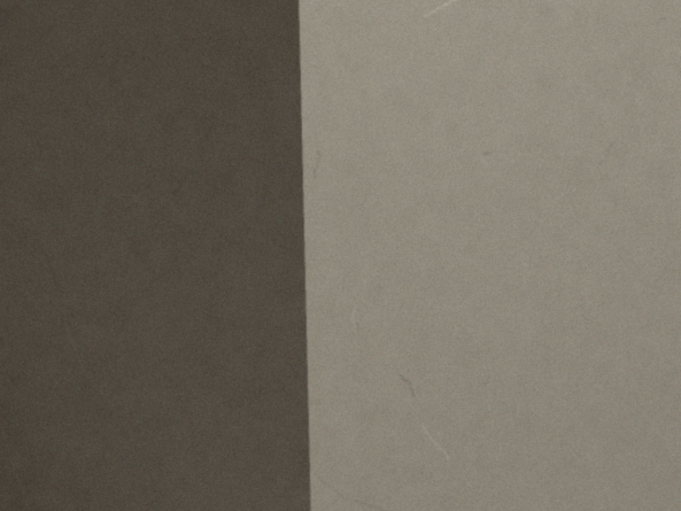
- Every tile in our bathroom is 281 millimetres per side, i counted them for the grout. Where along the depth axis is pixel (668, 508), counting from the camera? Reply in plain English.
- Pixel (668, 508) sits 322 millimetres from the camera.
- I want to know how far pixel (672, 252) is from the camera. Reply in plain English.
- The camera is separated from pixel (672, 252) by 305 millimetres.
